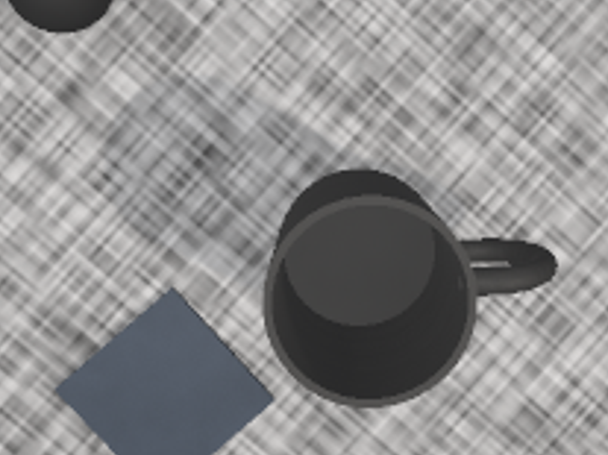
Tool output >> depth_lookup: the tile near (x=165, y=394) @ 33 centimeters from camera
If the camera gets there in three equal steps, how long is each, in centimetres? That would be 11 centimeters.
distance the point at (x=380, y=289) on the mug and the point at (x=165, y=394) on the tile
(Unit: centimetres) 7.5 centimeters
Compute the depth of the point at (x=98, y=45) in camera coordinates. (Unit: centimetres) 31.8 centimeters.
